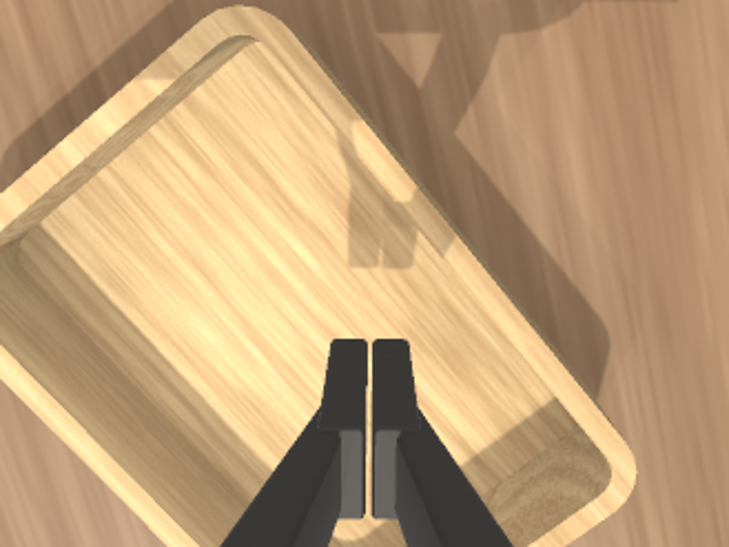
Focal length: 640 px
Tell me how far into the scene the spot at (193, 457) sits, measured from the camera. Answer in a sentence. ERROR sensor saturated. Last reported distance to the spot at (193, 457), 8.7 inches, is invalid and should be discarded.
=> The camera is 7.2 inches from the spot at (193, 457).
